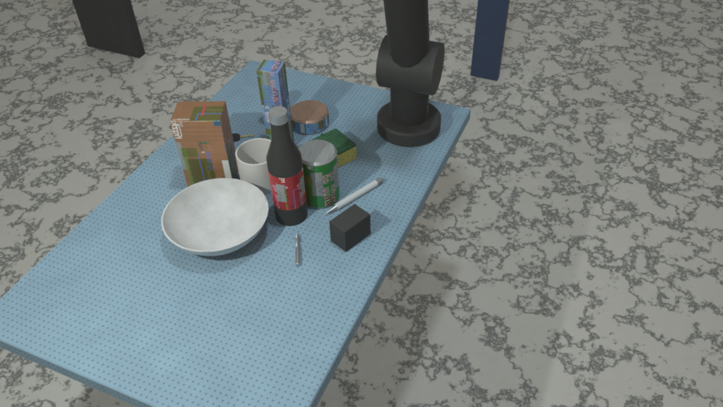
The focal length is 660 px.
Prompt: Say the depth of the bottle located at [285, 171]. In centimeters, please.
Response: About 110.4cm.

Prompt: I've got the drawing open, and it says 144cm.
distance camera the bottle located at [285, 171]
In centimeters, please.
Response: 144cm.

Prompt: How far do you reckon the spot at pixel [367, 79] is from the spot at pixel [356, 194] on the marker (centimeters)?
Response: About 203.9cm.

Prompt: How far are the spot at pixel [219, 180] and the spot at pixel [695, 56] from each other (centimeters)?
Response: About 310.5cm.

